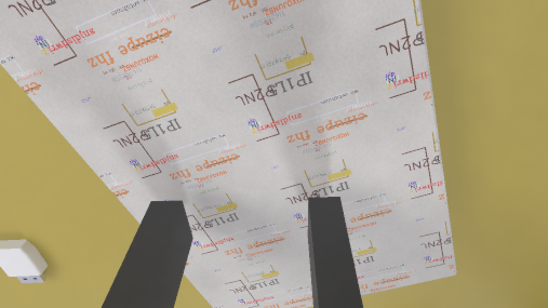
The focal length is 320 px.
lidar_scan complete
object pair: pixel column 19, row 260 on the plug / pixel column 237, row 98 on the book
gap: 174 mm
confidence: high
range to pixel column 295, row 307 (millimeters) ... 187
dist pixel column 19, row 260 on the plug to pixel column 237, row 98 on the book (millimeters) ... 174
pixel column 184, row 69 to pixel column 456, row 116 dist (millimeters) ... 119
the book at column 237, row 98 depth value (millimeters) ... 113
